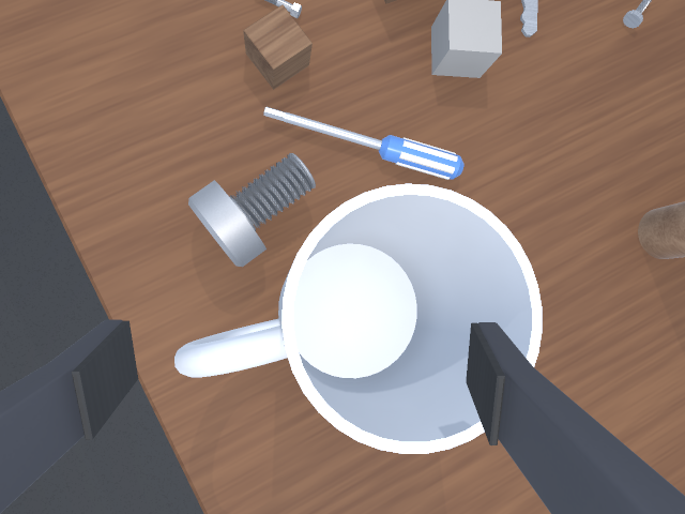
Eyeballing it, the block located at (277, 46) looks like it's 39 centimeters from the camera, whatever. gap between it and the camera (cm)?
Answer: 22.7
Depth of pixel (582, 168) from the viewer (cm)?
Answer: 26.7
